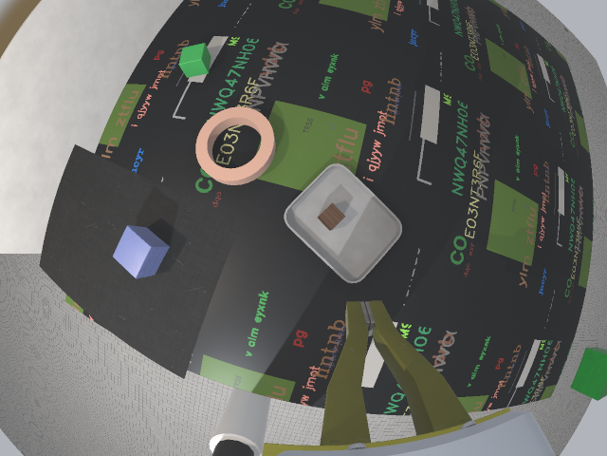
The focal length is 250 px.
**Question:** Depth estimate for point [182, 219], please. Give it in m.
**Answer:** 0.331

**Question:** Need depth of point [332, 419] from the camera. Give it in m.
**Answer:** 0.065

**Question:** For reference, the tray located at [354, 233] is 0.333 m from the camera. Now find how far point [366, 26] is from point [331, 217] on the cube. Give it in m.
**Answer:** 0.382

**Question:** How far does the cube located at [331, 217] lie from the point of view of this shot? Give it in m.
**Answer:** 0.309

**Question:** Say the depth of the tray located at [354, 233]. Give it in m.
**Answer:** 0.333

